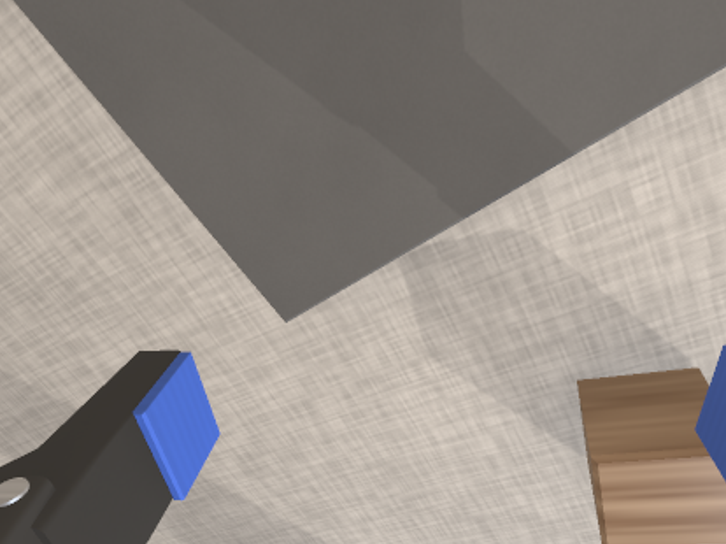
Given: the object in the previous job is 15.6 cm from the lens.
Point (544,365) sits 14.6 cm from the camera.
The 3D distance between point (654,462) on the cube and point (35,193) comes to 19.7 cm.
